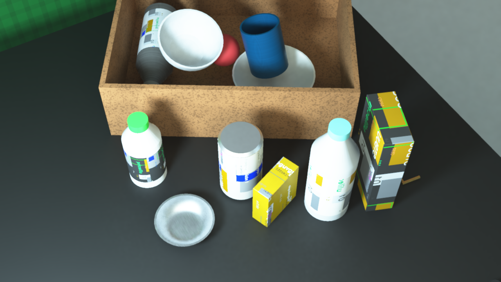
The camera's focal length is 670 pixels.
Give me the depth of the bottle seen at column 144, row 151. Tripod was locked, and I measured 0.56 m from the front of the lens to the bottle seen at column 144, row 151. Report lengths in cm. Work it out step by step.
Depth = 56.0 cm (from the question)
Answer: 56.0 cm
